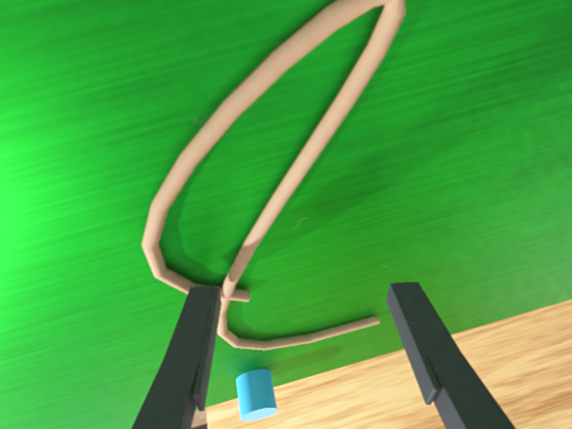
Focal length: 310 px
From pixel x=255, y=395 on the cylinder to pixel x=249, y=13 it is 8.1 inches.
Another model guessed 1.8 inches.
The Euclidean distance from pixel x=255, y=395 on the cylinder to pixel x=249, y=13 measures 8.1 inches.
